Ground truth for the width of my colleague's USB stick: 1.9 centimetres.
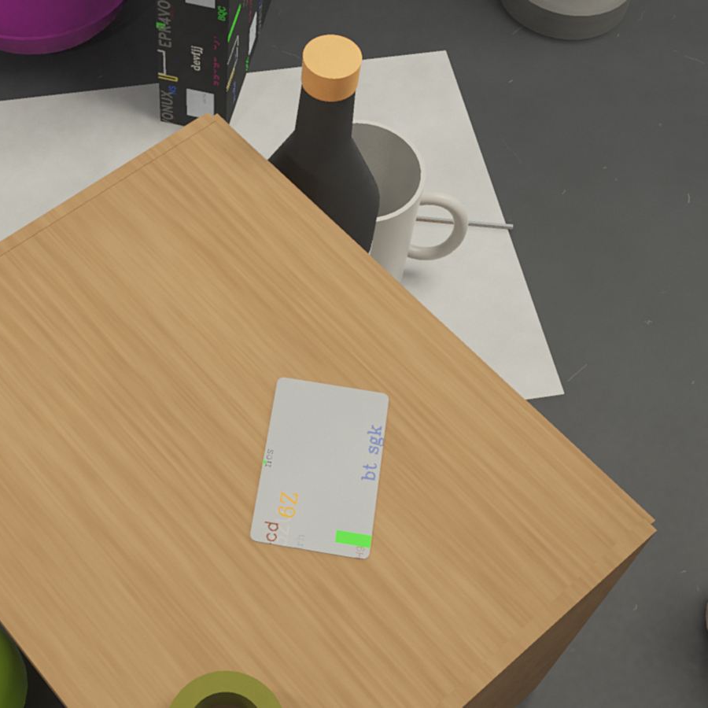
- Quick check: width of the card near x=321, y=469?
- 5.4 centimetres.
